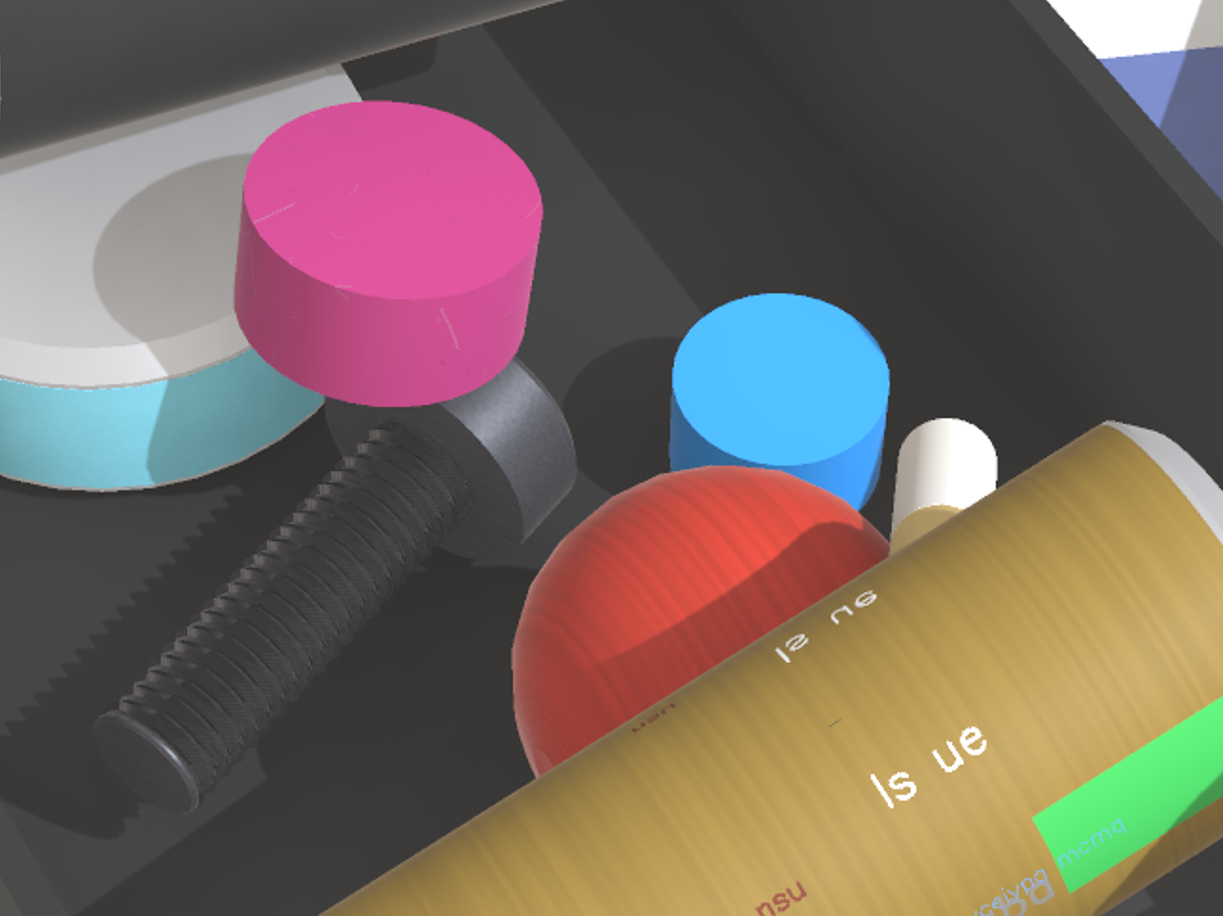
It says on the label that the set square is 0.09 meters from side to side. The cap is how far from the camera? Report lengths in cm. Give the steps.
True size ~ 4.3 cm
Opposite edges: (238, 233), (533, 275)
Size in the image = sqrt((533 - 238)**2 + (275 - 233)**2) = 298 px
Focal length ~ 4240 px
Distance from the camera = focal length * true size / size in the image = 4240 * 4.3 / 298 = 61.2 cm
